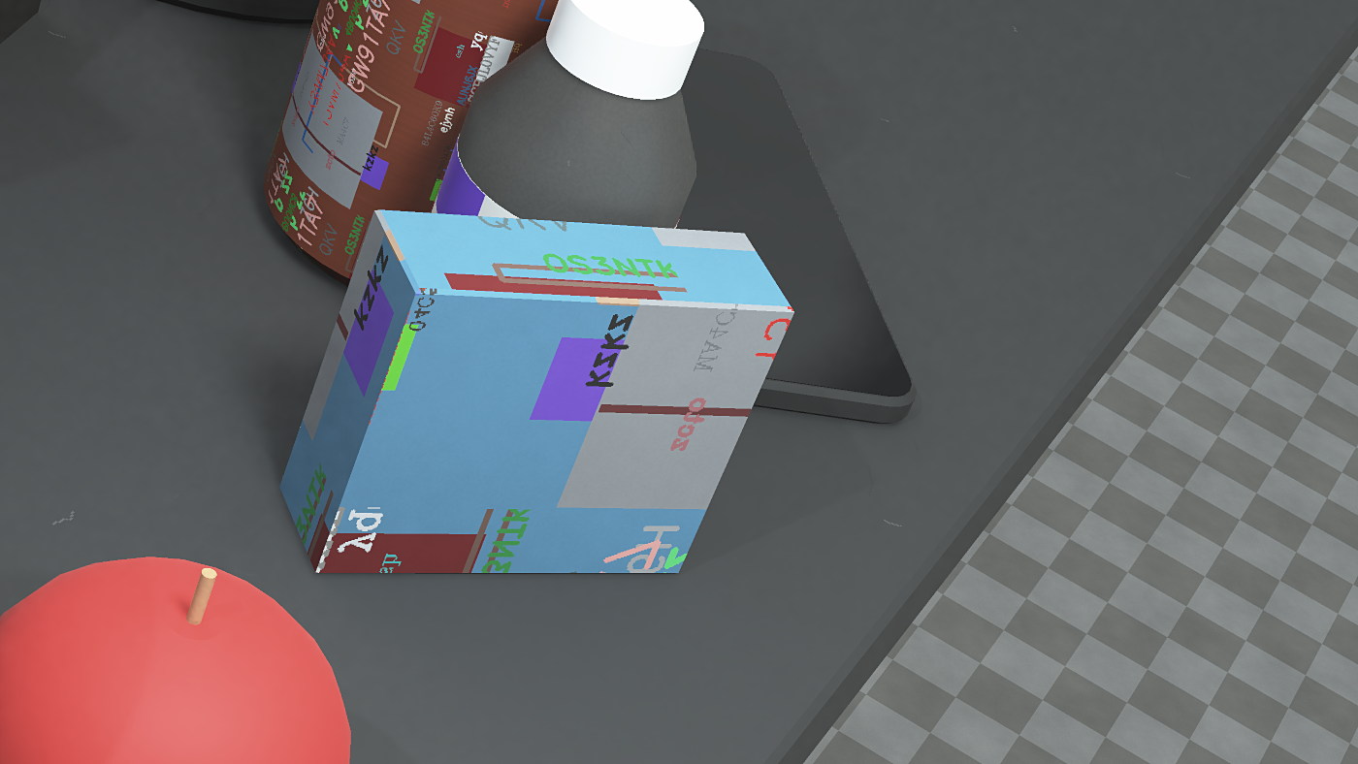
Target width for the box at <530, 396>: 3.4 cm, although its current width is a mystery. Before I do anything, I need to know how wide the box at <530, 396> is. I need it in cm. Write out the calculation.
Distance from the camera ≈ 62.1 cm
Endpoints: (314, 389), (746, 416)
Span in the image = sqrt((746 - 314)^2 + (416 - 389)^2) = 433 px
Focal length ≈ 3050 px
Real span = distance from the camera * span in the image / focal length = 62.1 * 433 / 3050 = 8.8 cm
